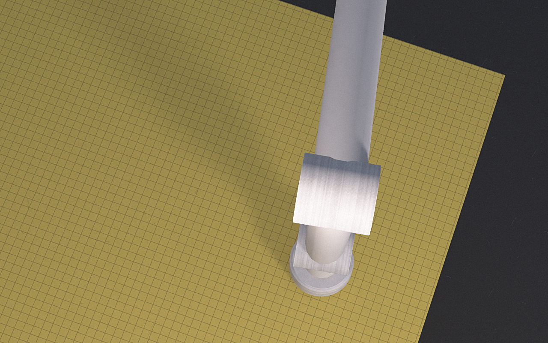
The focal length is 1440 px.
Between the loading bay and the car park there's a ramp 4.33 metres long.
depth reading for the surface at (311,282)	2.02 metres
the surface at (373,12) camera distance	1.5 metres
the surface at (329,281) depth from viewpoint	2.02 metres
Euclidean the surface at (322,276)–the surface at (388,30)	1.03 metres
